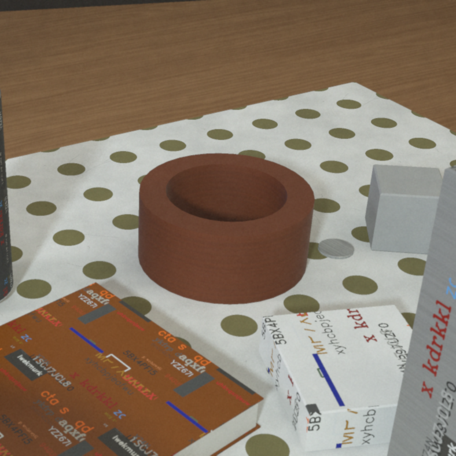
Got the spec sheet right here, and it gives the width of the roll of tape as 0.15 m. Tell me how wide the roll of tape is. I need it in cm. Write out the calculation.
Physical size = 15.0 cm (from the question)
There's nothing to calculate: the width is 15.0 cm.
